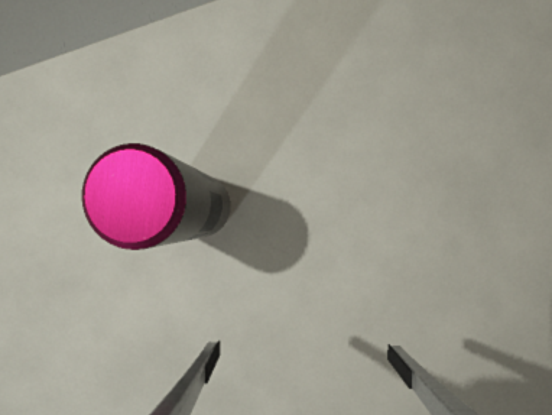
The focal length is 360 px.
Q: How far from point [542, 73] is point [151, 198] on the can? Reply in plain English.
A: Between point [151, 198] on the can and point [542, 73], the distance is 31.9 cm.
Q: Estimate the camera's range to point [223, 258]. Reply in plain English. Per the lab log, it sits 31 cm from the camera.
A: Point [223, 258] is at a depth of 31 cm.
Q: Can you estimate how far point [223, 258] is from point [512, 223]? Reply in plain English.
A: The segment joining point [512, 223] and point [223, 258] has a length of 24.3 cm.
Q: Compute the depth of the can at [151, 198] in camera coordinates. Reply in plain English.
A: The can at [151, 198] has a depth from the camera of 17.7 cm.
